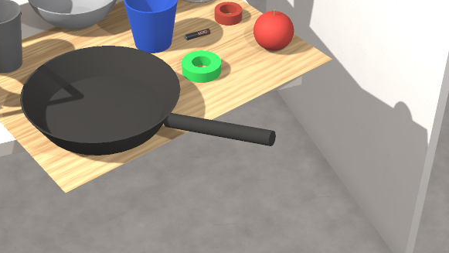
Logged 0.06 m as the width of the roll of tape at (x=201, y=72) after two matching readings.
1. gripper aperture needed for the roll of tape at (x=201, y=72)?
0.06 m
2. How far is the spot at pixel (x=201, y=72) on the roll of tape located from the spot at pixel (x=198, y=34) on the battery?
0.12 m
